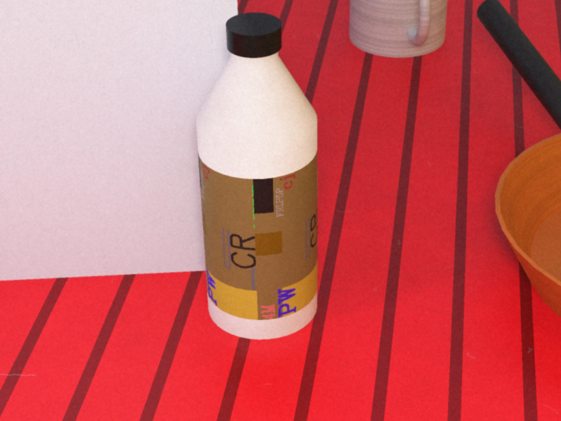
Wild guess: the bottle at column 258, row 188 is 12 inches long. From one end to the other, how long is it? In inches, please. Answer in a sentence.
The longest visible dimension of the bottle at column 258, row 188 is 7.7 inches.

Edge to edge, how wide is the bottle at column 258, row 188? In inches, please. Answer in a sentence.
For the bottle at column 258, row 188, the width is 2.6 inches.

